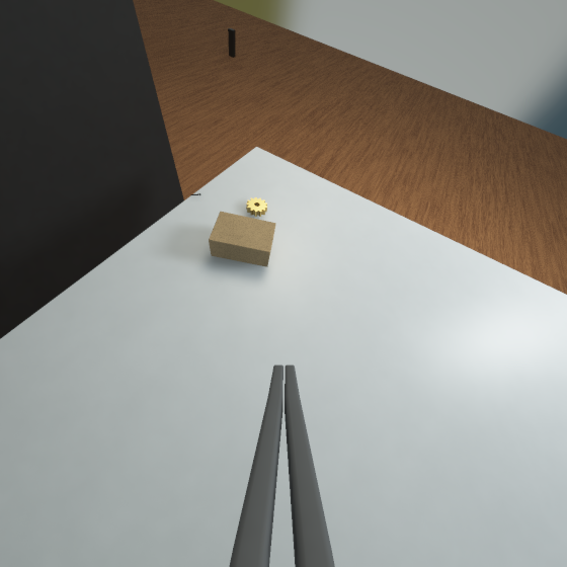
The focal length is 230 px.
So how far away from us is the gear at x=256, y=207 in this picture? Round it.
47cm
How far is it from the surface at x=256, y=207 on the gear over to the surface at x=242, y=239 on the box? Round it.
12cm
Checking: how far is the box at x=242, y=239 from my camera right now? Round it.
38cm
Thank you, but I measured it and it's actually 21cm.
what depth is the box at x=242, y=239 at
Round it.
21cm
